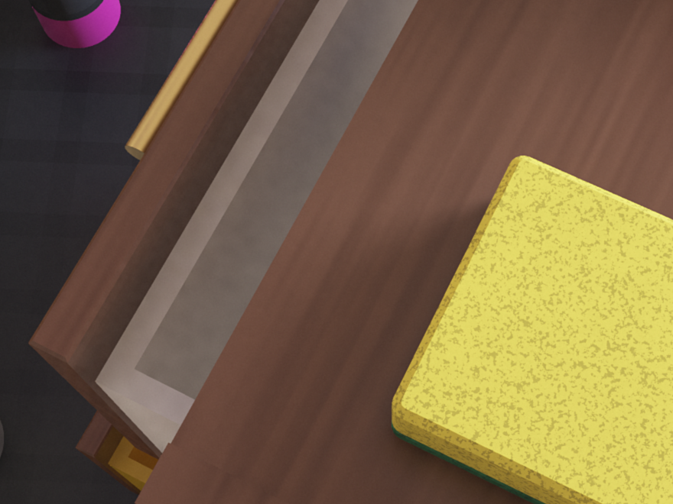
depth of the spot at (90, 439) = 66 cm
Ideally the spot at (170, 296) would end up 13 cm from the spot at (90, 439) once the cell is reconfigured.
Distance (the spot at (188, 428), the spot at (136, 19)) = 68.2 cm
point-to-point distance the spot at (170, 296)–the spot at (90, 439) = 32.4 cm
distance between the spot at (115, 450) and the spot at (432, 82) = 41.8 cm
